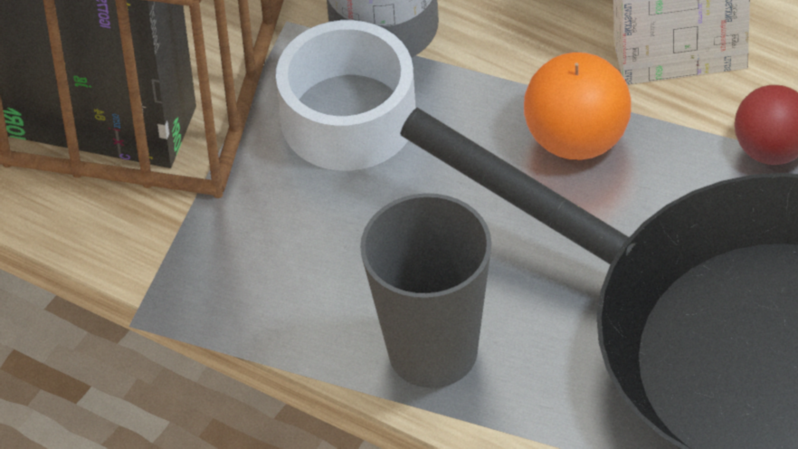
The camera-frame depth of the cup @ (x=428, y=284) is 2.8 metres.
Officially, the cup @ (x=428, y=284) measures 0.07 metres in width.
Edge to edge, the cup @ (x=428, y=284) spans 0.07 metres.
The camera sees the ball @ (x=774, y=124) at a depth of 2.67 metres.
